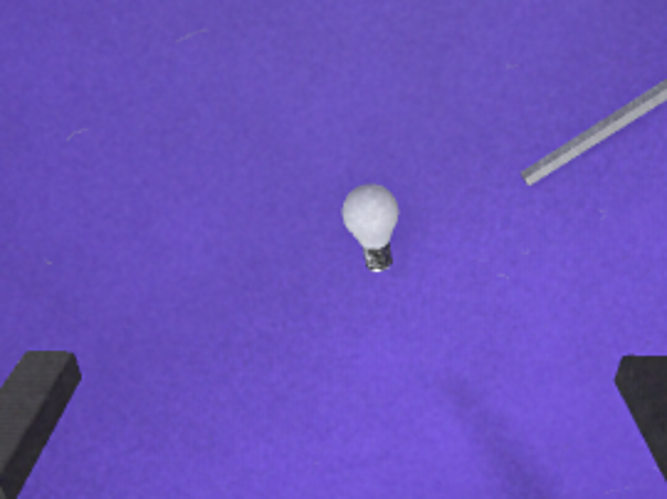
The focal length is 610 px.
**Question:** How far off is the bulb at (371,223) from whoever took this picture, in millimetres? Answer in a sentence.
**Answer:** The camera is separated from the bulb at (371,223) by 239 mm.

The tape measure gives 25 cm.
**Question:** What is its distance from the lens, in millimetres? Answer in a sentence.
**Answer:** Relative to the camera, the bulb at (371,223) sits at a depth of 250 mm.

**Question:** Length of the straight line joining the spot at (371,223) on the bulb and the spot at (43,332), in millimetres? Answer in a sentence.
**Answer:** The Euclidean distance from the spot at (371,223) on the bulb to the spot at (43,332) measures 194 mm.

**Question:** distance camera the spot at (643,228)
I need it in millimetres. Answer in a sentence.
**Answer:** In camera coordinates, the spot at (643,228) has a depth of 269 mm.

